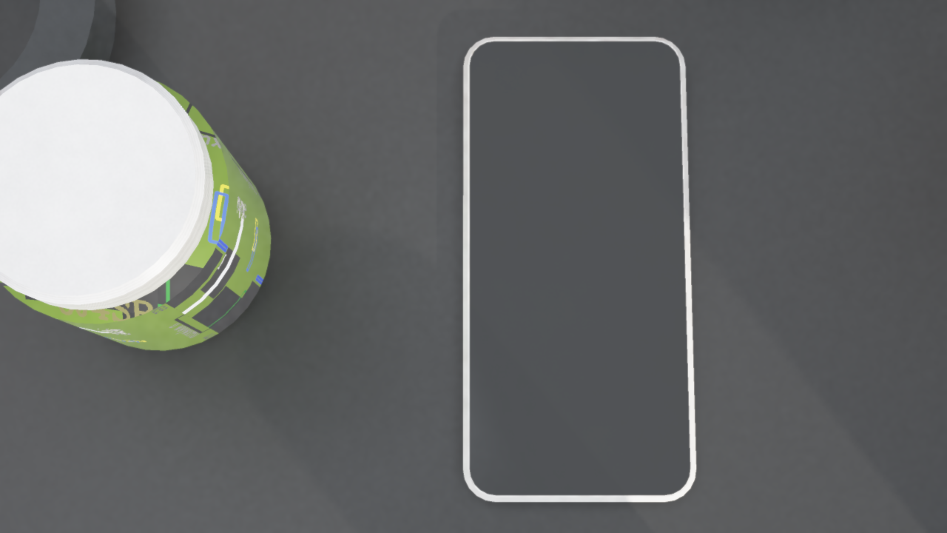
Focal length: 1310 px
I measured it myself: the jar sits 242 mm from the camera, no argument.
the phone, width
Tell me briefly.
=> 53 mm wide.
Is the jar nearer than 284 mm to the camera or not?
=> yes
